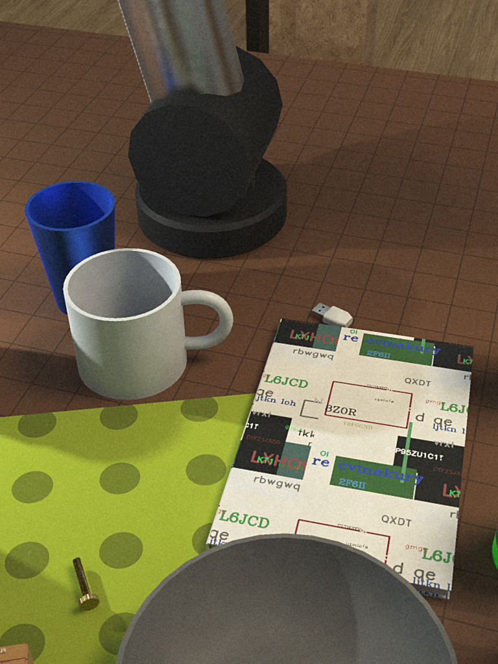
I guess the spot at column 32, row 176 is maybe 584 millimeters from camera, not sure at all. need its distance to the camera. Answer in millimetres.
917
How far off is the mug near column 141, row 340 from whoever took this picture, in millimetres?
649
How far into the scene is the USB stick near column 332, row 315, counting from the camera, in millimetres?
739
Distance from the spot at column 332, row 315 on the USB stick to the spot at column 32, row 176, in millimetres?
361
